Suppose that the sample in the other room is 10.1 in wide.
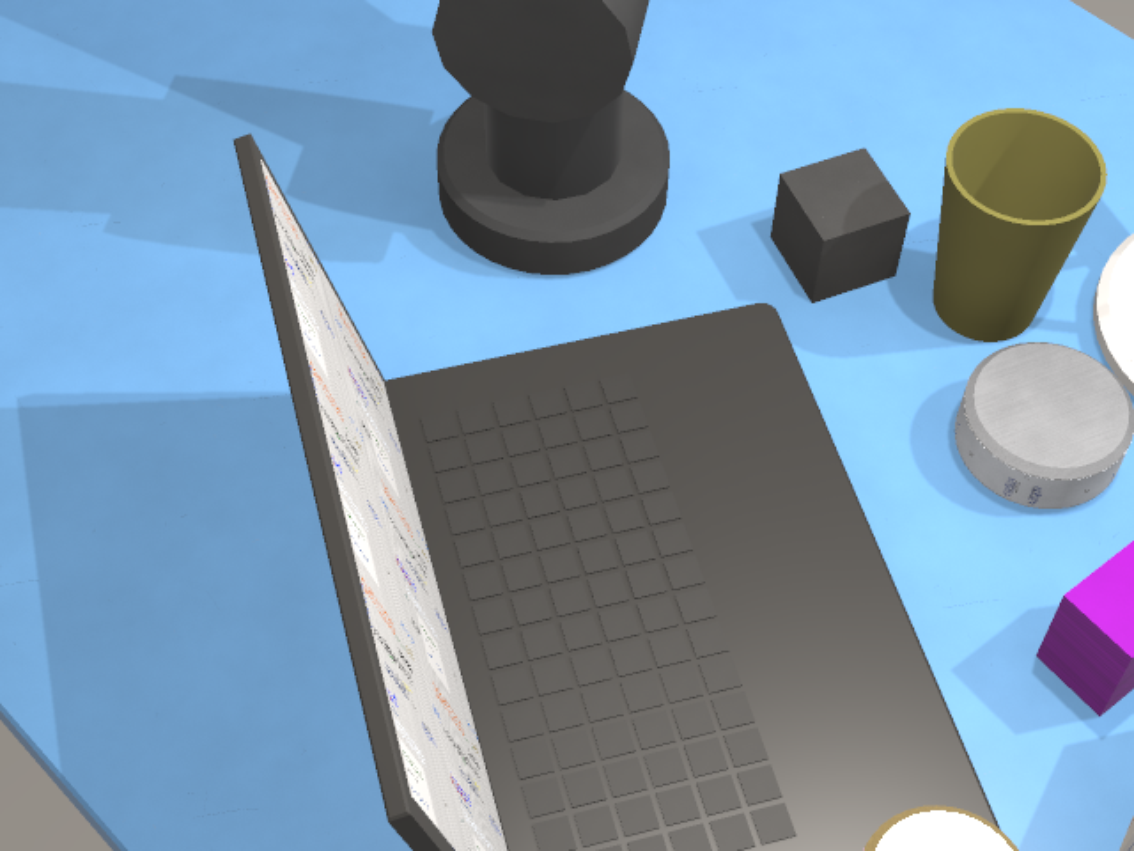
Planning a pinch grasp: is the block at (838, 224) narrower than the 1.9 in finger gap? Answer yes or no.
No.
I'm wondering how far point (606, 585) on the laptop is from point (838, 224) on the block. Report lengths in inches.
9.3 in.
